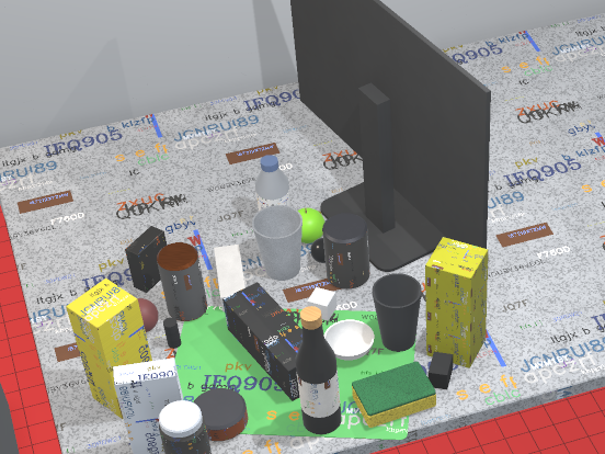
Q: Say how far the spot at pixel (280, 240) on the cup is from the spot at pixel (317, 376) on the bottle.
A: 0.34 m.
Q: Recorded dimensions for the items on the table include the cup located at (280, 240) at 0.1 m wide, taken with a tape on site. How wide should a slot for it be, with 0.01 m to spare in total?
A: 0.11 m.
